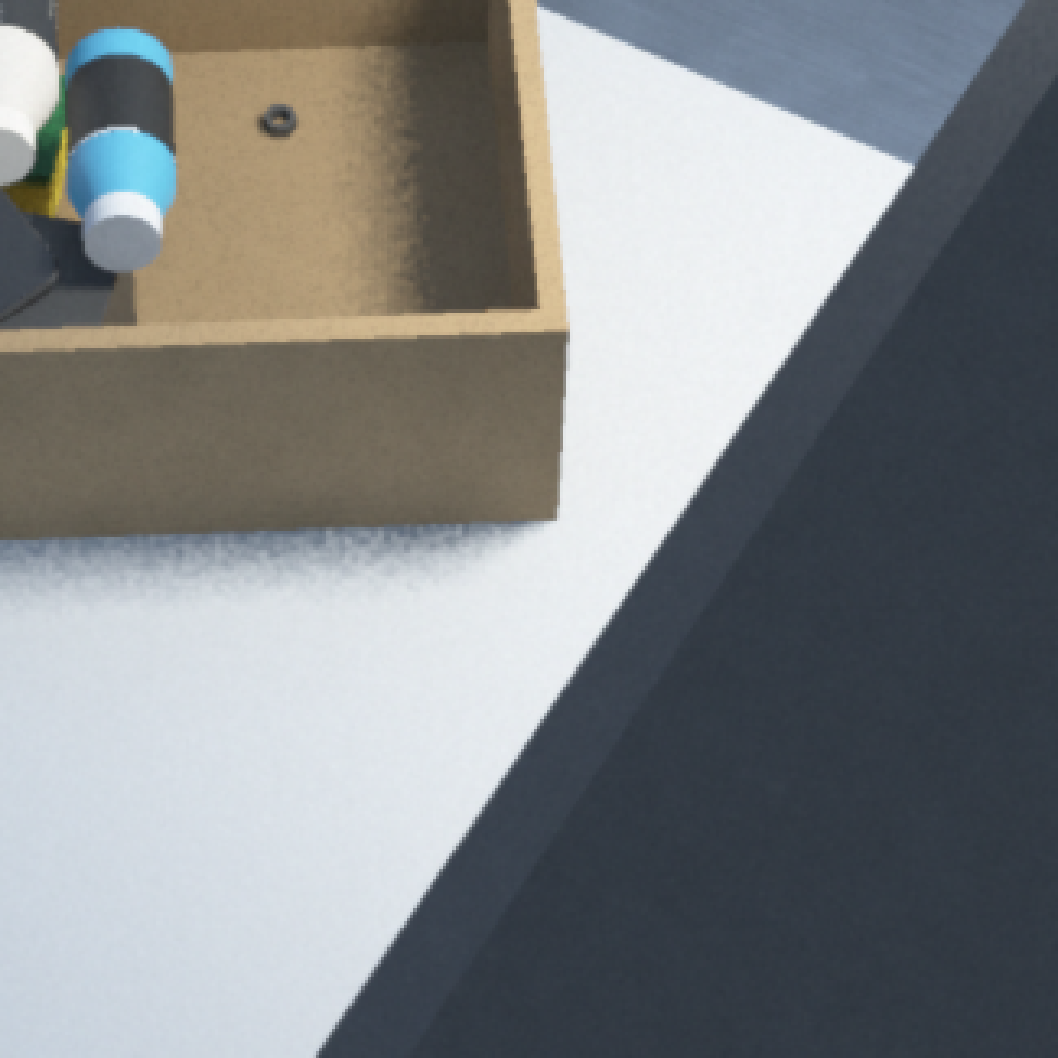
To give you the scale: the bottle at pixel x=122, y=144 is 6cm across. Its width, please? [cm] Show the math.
Actual size ≈ 6.0 cm (as stated)
No estimate is needed, so the answer is 6.0 cm.
